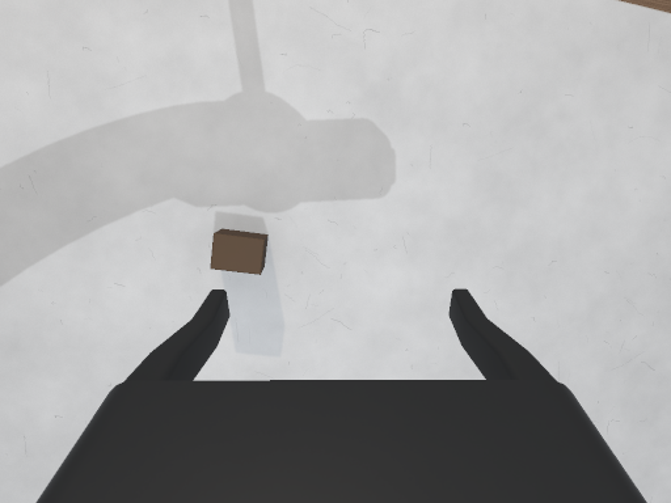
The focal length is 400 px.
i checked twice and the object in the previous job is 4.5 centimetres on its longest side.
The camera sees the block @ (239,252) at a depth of 29.2 centimetres.
